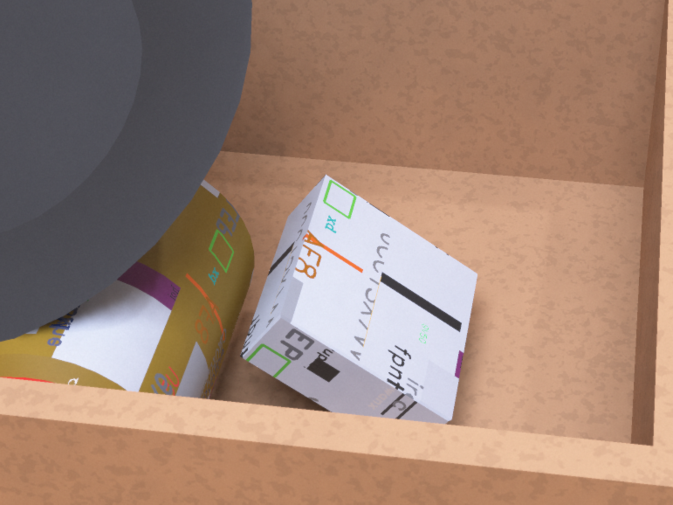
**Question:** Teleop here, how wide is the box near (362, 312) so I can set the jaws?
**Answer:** Close to 0.082 m.

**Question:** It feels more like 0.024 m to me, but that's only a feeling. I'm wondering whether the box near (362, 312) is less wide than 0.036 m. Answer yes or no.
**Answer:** no

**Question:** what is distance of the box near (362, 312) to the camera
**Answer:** Estimated at 0.554 m.

